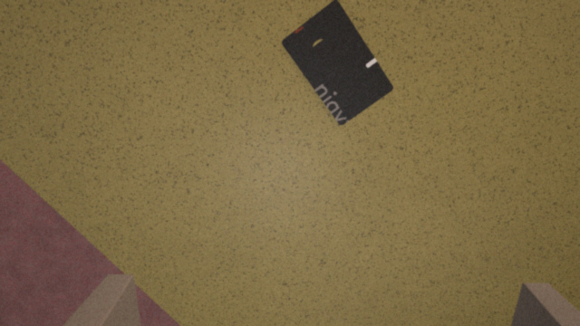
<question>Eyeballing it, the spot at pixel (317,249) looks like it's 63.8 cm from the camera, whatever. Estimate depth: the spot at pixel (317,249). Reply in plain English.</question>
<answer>The spot at pixel (317,249) sits 36.9 cm from the camera.</answer>
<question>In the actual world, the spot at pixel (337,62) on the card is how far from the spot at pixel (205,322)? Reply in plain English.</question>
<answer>Between the spot at pixel (337,62) on the card and the spot at pixel (205,322), the distance is 28.8 cm.</answer>
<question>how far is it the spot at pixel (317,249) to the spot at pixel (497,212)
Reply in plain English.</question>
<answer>The 3D distance between the spot at pixel (317,249) and the spot at pixel (497,212) comes to 17 cm.</answer>
